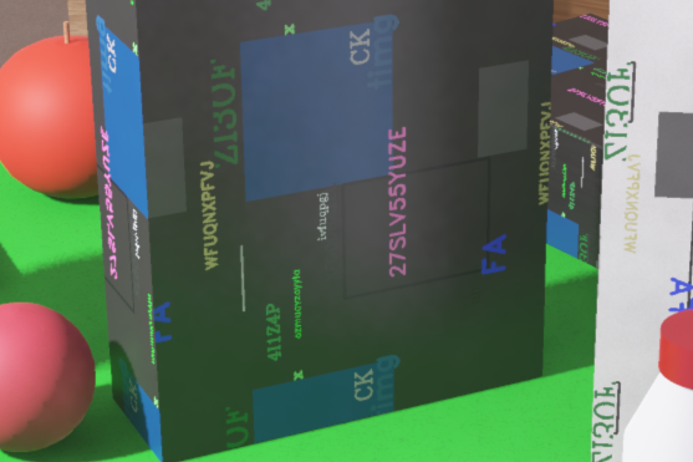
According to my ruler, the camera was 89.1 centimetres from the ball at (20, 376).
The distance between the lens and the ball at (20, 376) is 89.1 centimetres.
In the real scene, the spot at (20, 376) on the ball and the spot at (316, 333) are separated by 12.3 centimetres, point to point.
